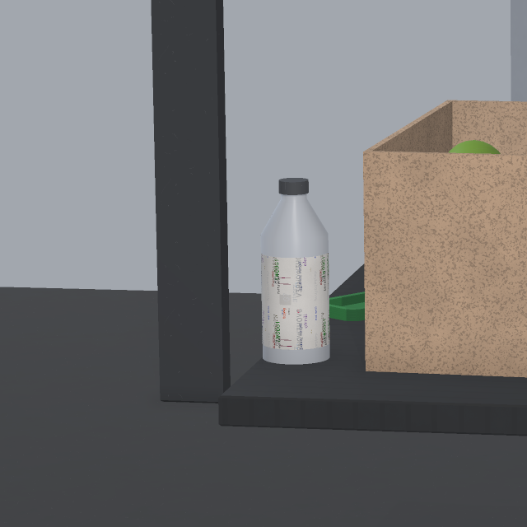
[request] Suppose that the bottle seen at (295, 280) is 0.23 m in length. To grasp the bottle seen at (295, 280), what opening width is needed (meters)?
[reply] 0.08 m.
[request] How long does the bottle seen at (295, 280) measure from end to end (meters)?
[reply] 0.23 m.
